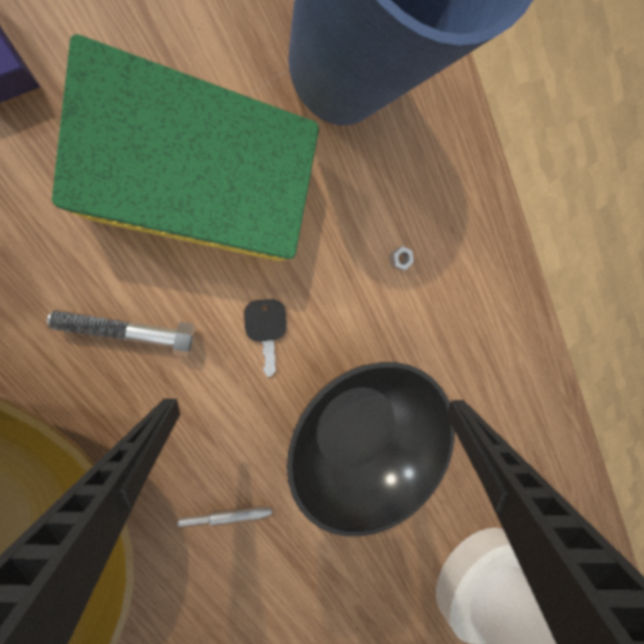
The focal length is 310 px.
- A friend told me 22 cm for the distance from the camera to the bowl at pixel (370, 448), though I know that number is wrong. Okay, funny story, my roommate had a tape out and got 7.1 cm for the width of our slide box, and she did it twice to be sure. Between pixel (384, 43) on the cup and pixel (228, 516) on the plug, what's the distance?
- Roughly 24.1 cm
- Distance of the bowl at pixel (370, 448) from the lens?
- Roughly 21.8 cm
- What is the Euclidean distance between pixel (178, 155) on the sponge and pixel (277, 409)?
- Roughly 14.5 cm
